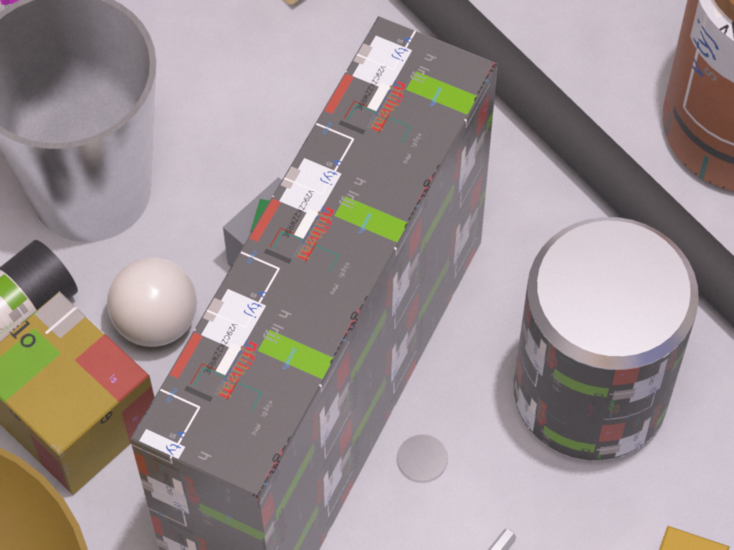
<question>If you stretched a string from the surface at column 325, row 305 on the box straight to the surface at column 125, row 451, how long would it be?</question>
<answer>About 18.9cm.</answer>
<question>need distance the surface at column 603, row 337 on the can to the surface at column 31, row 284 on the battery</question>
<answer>About 28cm.</answer>
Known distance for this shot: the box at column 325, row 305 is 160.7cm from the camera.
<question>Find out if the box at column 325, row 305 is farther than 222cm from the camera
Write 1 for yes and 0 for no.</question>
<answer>0</answer>
